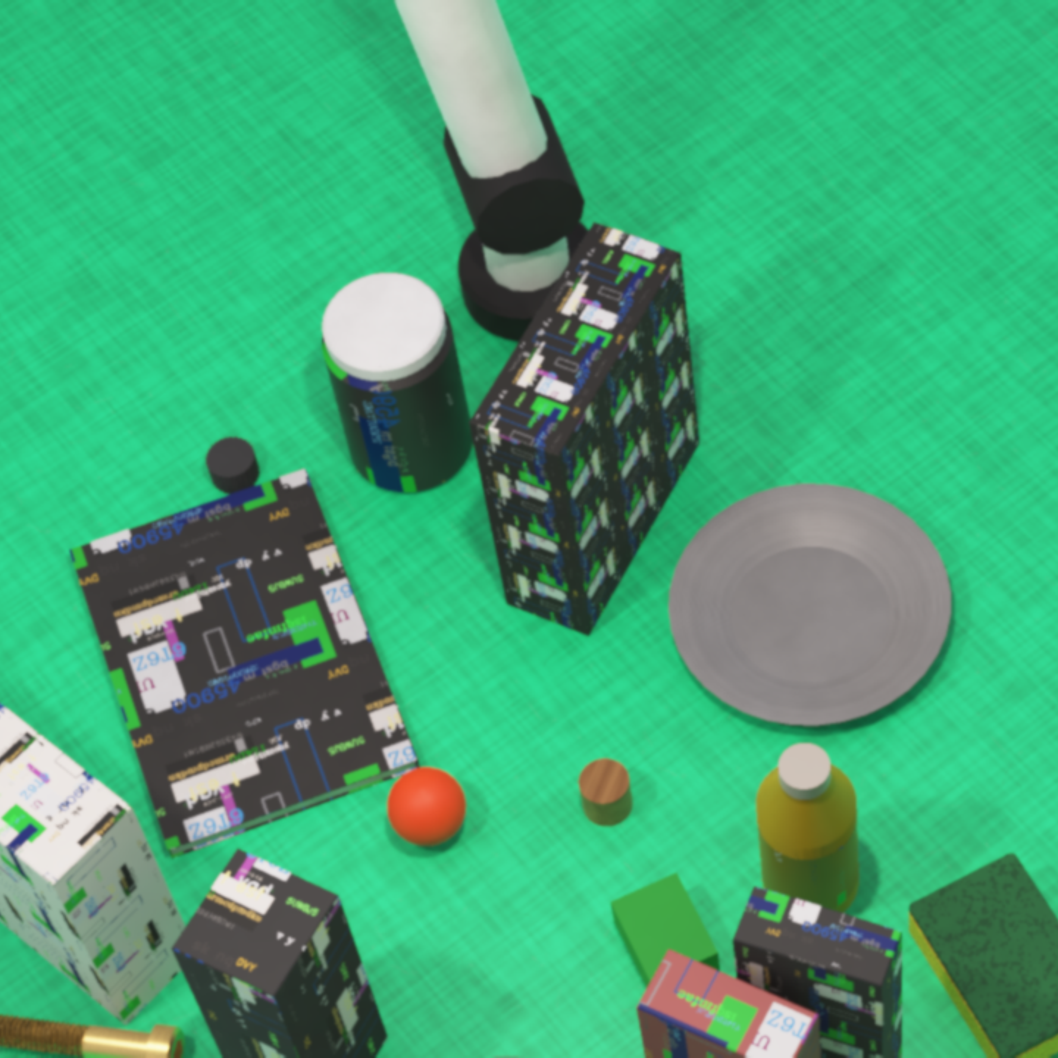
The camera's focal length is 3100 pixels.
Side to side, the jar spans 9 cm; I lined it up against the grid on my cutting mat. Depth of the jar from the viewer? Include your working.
Physical span = 9.0 cm (your figure)
Edges: (335, 399), (458, 366)
Span in pixels = sqrt((458 - 335)**2 + (399 - 366)**2) = 127 px
Distance from the camera = focal length * physical span / span in pixels = 3100 * 9.0 / 127 = 219.7 cm
